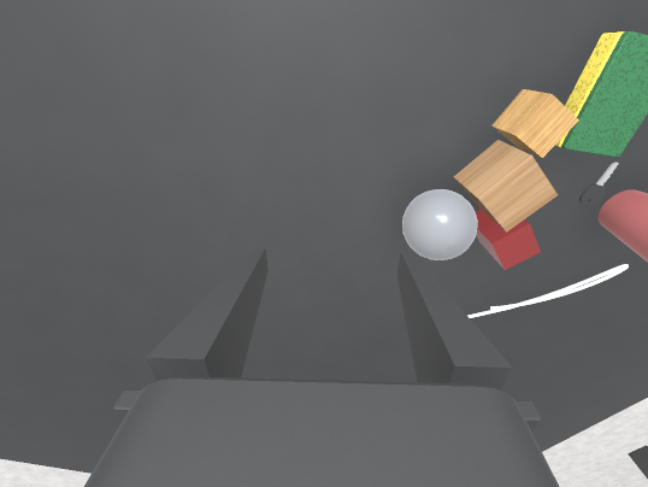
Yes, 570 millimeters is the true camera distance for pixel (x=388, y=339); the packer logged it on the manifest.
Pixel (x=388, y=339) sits 570 millimeters from the camera.
